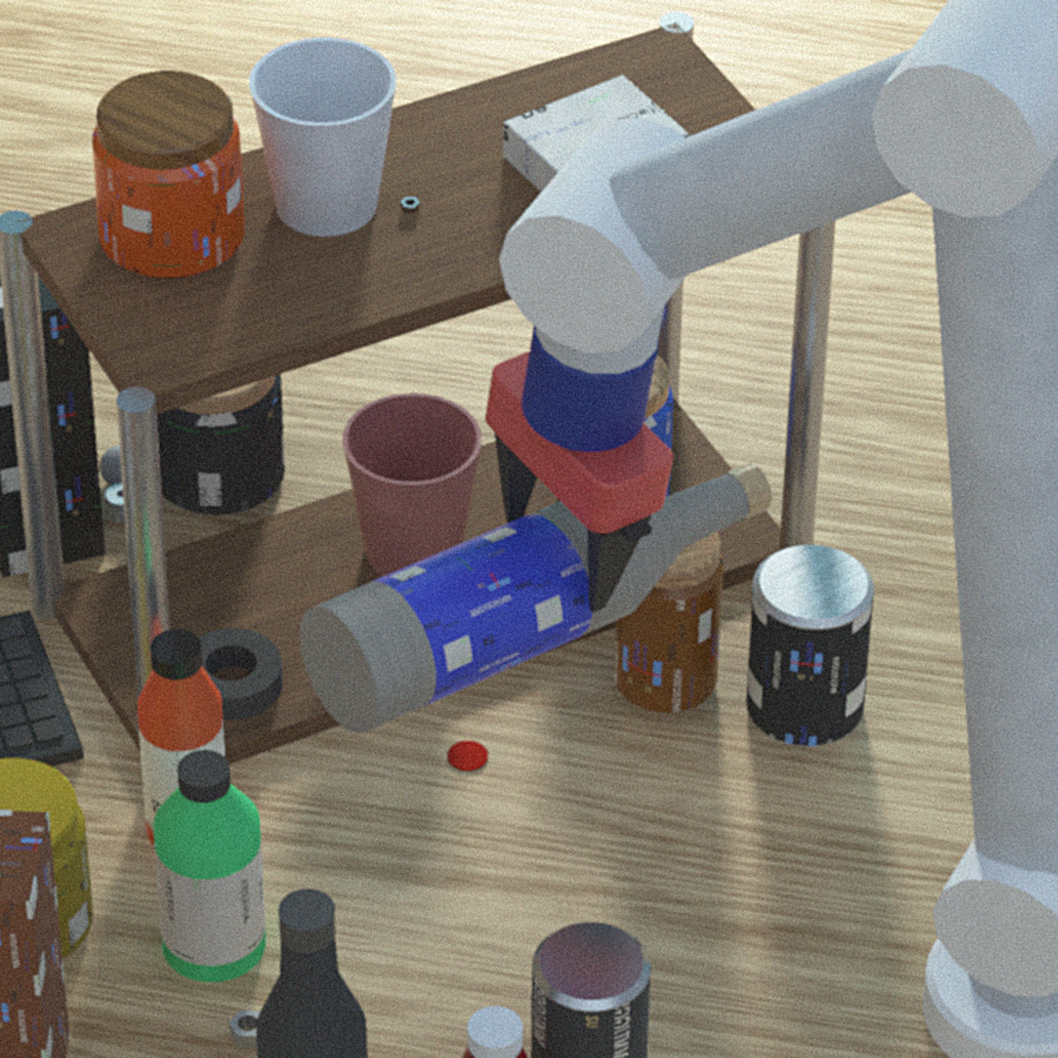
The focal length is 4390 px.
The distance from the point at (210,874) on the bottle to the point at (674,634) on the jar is 1.2 feet.
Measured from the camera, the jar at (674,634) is 8.9 feet away.
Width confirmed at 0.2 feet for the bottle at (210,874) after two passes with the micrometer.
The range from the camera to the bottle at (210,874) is 8.3 feet.
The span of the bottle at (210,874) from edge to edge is 0.2 feet.
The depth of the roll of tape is 9 feet.
